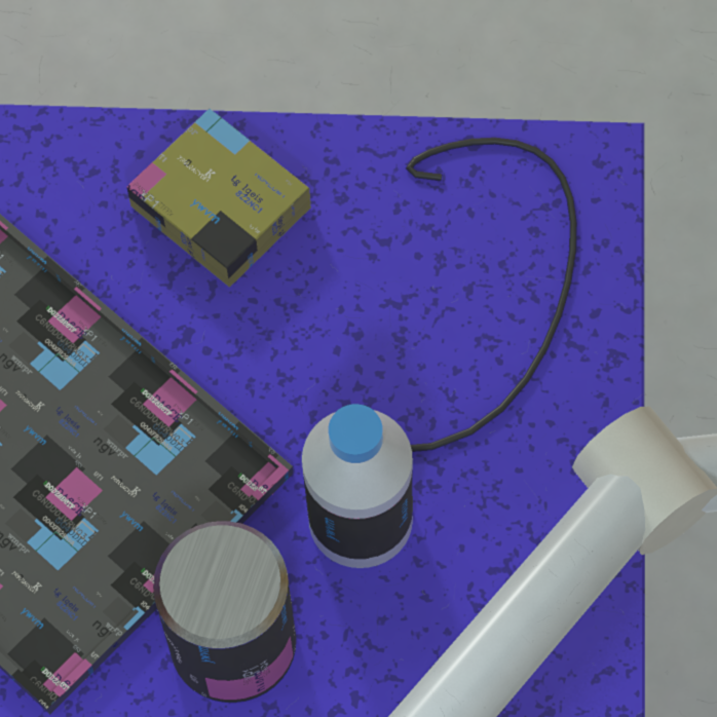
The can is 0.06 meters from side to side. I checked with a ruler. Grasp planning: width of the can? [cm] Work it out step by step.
Physical span: about 6.0 cm (as stated)
No estimate is needed, so the answer is 6.0 cm.
